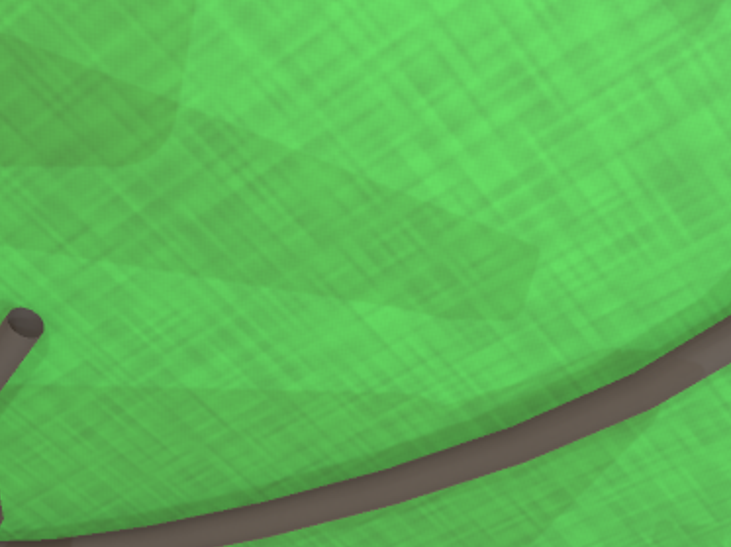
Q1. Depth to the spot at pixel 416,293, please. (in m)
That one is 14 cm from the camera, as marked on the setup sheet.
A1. 0.14 meters from the camera.

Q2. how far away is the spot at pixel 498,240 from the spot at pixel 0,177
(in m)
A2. I get 0.065 meters.

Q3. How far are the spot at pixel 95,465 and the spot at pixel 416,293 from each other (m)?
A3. I get 0.061 meters.

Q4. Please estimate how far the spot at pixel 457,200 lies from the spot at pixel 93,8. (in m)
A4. Straight line: 0.05 meters.

